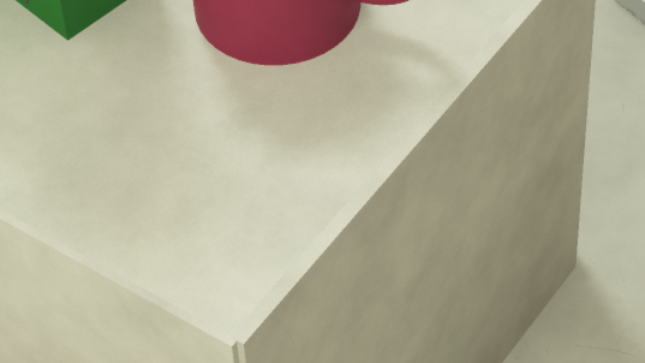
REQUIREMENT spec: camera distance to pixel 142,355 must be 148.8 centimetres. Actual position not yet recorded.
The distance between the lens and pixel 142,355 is 96.2 centimetres.
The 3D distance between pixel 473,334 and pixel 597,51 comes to 28.6 centimetres.
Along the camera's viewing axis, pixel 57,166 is 97.3 centimetres out.
